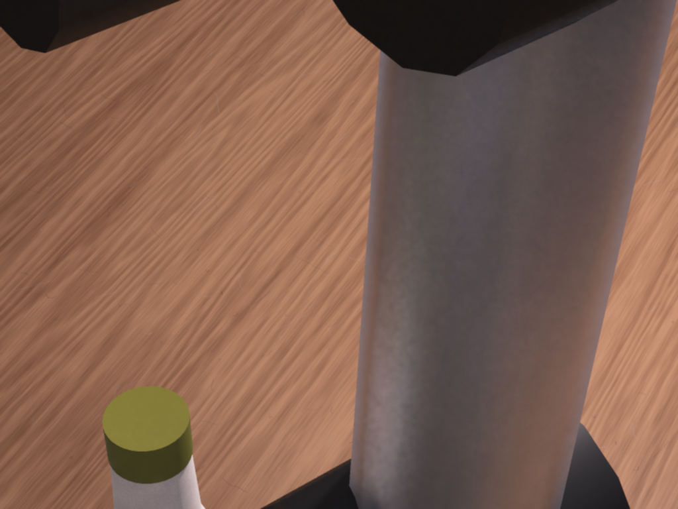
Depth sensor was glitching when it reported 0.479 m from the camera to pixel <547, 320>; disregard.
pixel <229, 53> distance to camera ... 1.126 m
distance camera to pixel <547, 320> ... 0.51 m
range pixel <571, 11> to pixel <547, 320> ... 0.138 m
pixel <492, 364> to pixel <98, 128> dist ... 0.592 m
